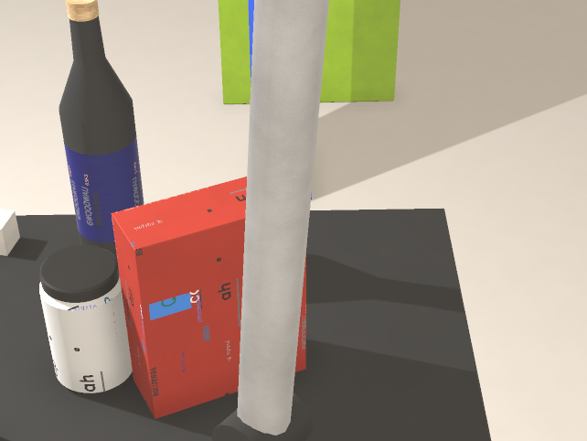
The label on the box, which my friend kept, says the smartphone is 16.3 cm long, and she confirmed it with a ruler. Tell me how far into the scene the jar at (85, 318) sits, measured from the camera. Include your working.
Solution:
Real size ≈ 14.3 cm
Edge pixels: (74, 245), (94, 392)
Size in pixels = √((94 - 74)² + (392 - 245)²) = 148 px
Focal length ≈ 1110 px
Depth = focal length × real size / size in pixels = 1110 × 14.3 / 148 = 107.2 cm
